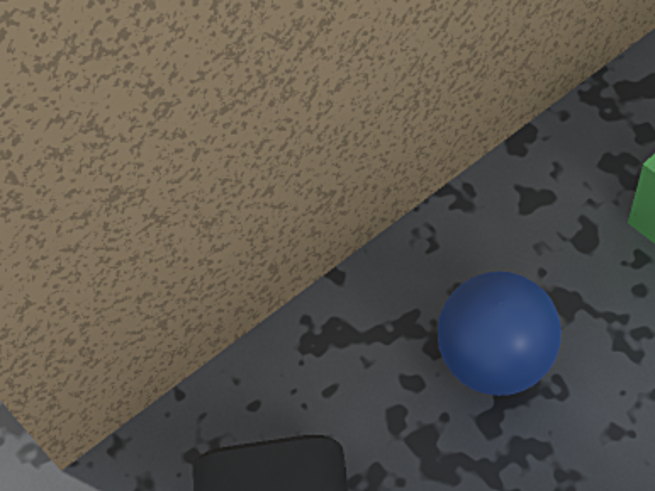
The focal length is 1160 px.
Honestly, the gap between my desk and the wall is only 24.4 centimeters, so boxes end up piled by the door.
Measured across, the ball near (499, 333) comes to 3.2 centimeters.
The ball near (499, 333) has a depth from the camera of 29.8 centimeters.
